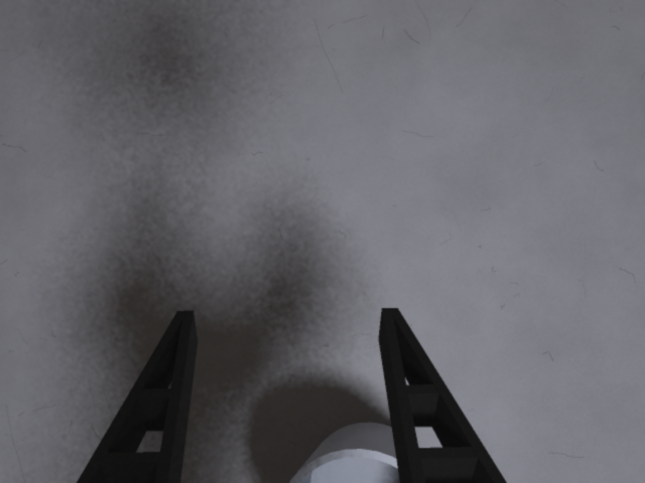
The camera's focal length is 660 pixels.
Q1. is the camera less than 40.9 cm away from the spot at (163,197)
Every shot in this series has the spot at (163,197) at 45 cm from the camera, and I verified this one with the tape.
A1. no

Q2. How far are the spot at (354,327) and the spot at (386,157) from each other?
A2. 11.3 cm

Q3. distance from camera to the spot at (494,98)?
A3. 43.7 cm

